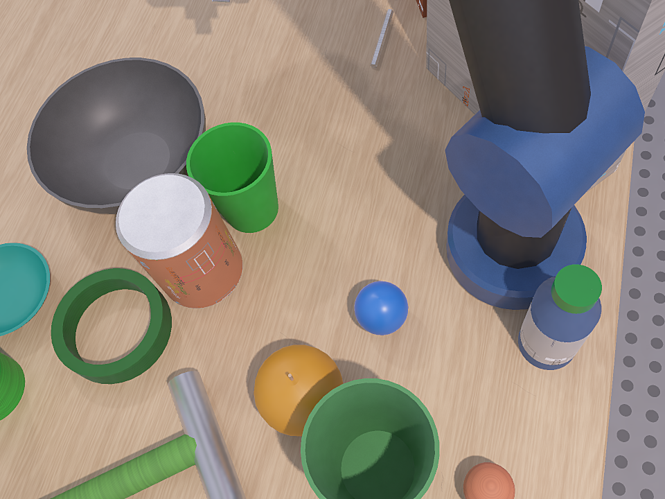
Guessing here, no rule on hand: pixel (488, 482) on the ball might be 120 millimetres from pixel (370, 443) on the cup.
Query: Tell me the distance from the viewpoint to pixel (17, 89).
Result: 734 millimetres
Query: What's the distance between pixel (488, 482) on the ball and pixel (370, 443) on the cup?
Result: 97 millimetres
